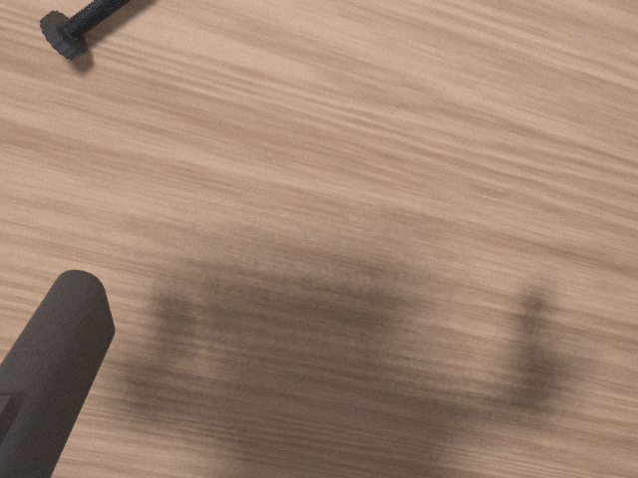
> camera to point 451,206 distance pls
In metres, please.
0.144 meters, roughly.
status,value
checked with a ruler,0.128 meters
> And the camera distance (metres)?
It's 0.128 meters away.
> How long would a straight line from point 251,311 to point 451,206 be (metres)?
0.055 meters
